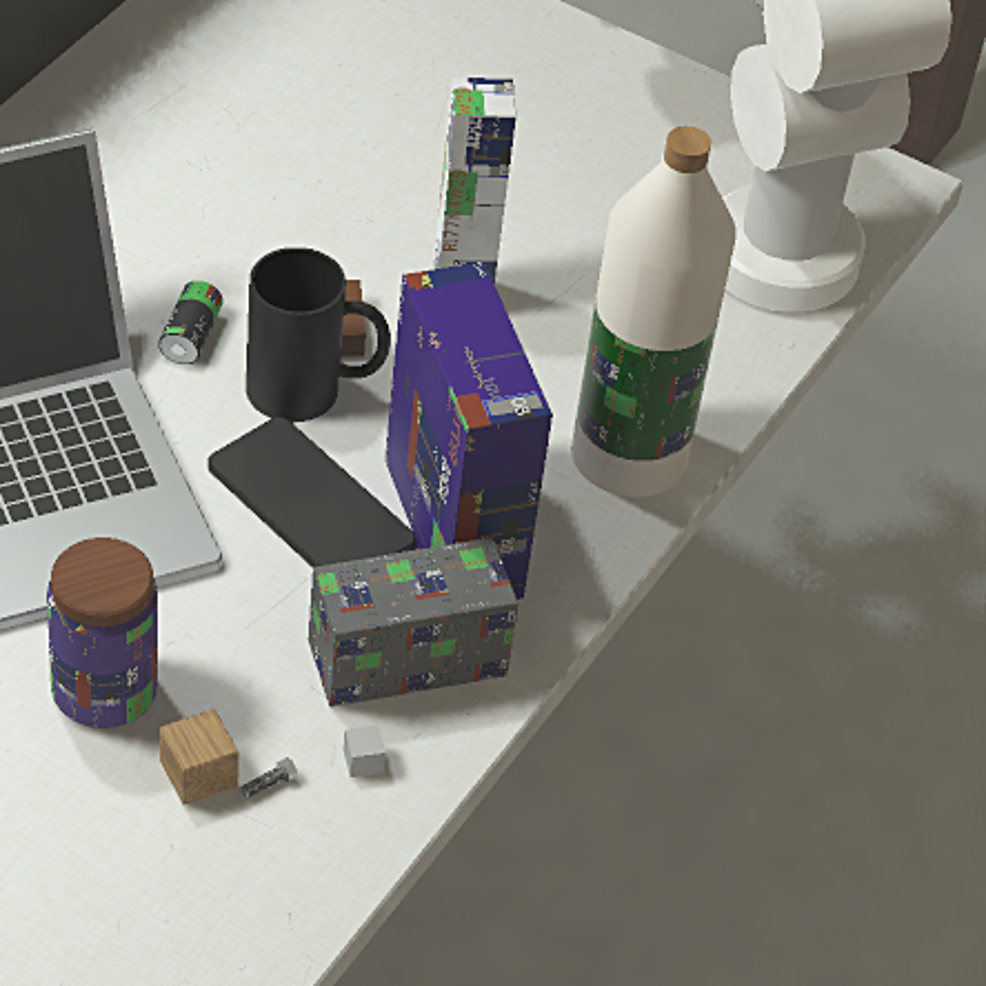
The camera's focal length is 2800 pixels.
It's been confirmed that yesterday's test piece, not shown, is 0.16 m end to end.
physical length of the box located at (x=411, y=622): 0.15 m
